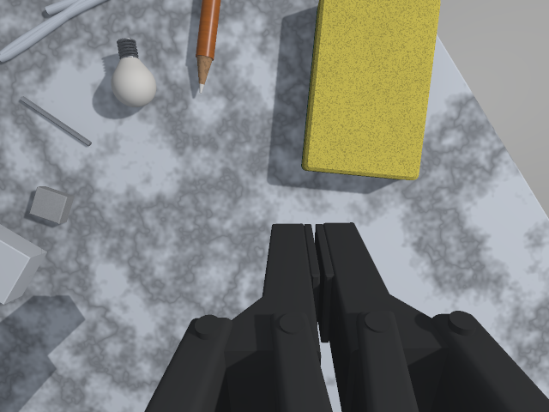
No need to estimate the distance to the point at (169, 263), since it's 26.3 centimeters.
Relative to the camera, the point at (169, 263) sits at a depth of 26.3 centimeters.
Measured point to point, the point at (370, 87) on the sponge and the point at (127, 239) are 19.1 centimeters apart.
